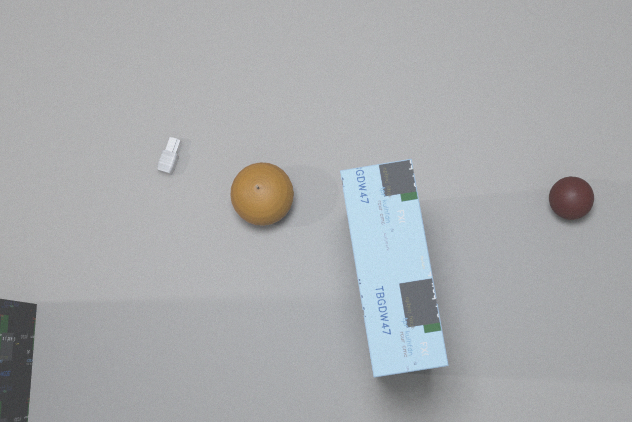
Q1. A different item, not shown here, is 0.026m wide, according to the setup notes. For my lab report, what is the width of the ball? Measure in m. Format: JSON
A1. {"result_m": 0.041}

